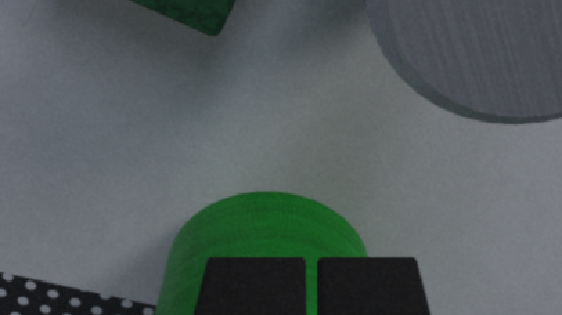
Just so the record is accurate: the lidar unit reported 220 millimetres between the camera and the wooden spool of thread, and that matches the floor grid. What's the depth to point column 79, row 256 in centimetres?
Roughly 33.3cm.
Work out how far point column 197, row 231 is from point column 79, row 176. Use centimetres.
Roughly 5.3cm.
